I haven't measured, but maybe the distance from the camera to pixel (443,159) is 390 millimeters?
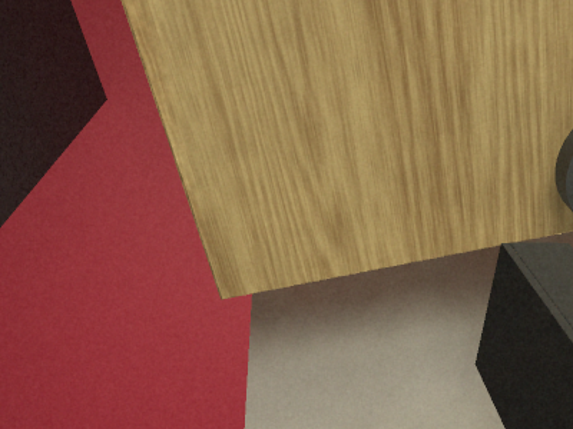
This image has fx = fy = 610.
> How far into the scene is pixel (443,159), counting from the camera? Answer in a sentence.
The depth is 401 millimeters.
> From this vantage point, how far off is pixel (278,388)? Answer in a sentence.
It's 517 millimeters away.
